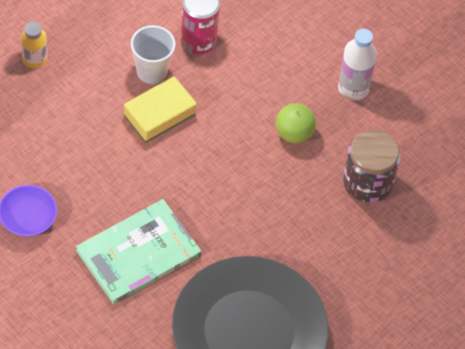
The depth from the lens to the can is 3.36 meters.
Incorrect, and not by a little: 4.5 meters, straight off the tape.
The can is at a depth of 4.5 meters.
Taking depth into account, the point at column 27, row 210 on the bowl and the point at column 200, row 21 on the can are 0.61 meters apart.
